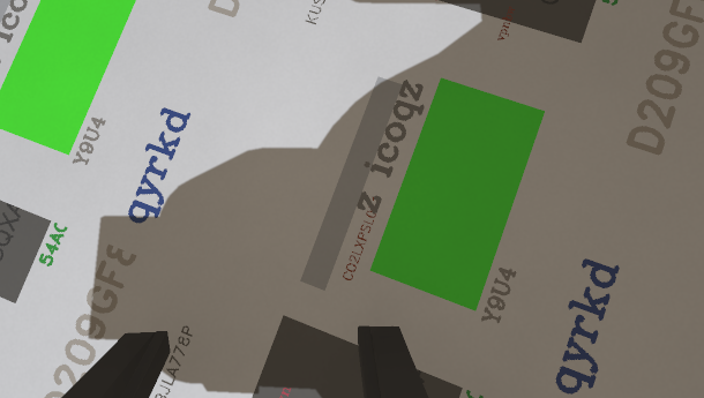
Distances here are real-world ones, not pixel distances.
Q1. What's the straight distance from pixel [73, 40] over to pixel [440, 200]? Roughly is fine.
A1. About 9 cm

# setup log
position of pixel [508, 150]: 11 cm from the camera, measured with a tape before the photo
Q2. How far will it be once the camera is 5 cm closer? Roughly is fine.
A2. 6 cm

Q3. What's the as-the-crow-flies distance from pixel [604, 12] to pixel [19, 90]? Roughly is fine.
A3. About 13 cm

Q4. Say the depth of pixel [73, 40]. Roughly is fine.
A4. About 12 cm

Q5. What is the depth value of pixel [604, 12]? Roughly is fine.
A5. About 11 cm

